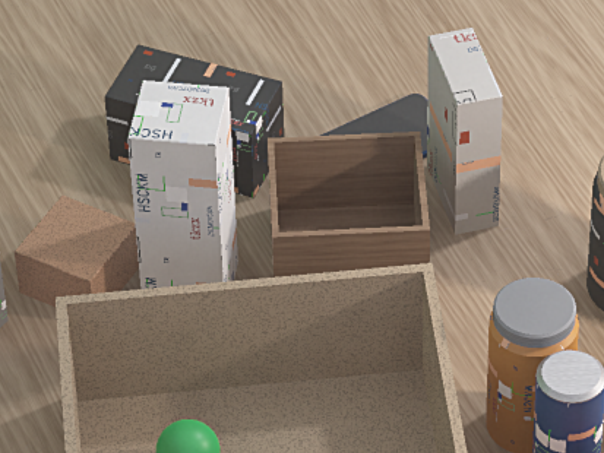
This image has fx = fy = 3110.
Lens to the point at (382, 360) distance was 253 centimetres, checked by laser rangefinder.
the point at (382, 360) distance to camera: 253 centimetres
